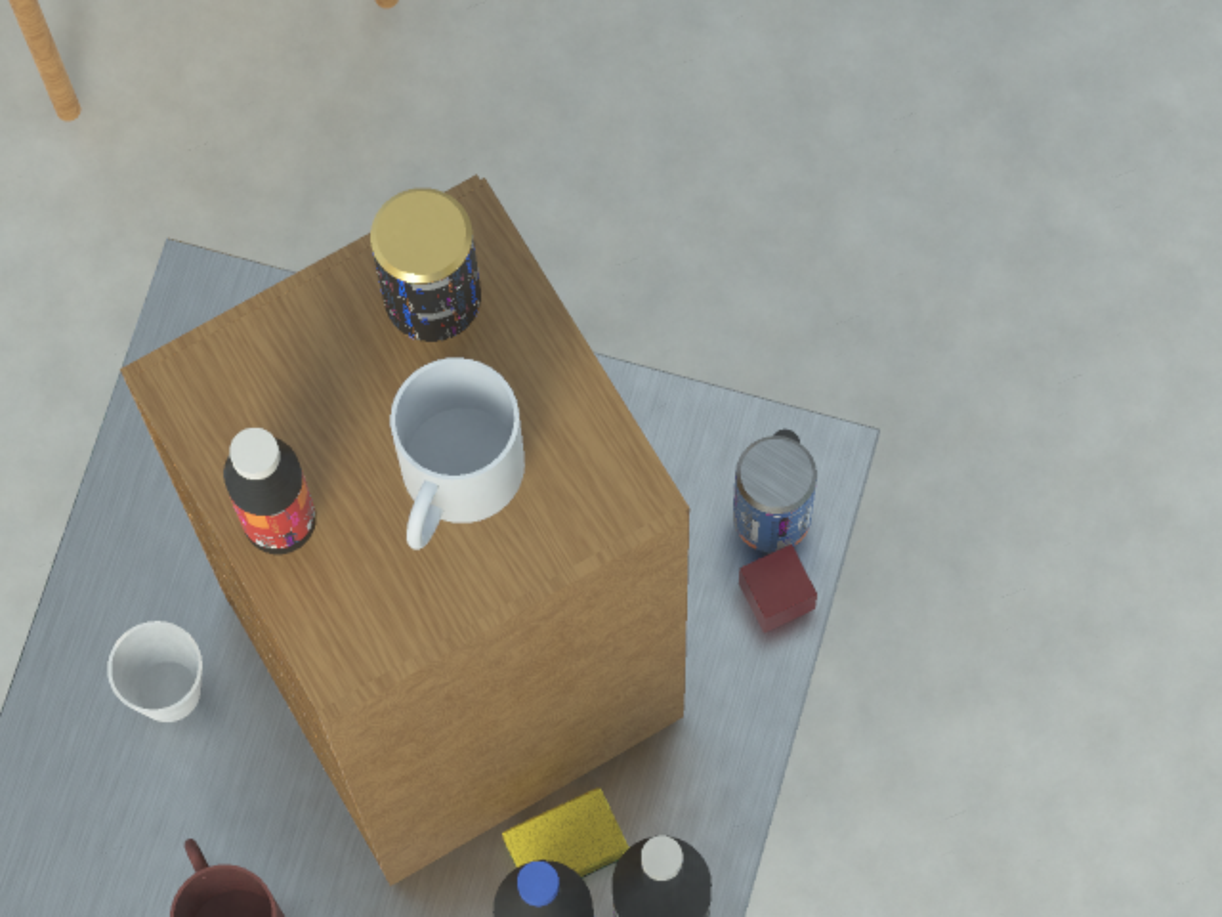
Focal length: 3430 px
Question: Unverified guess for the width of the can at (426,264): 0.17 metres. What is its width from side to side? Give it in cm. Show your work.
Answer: Depth ≈ 221.0 cm
Opposite edges: (379, 274), (474, 255)
Span in the image = √((474 − 379)² + (274 − 255)²) = 97 px
True span = depth × span in the image / focal length = 221.0 × 97 / 3430 = 6.2 cm
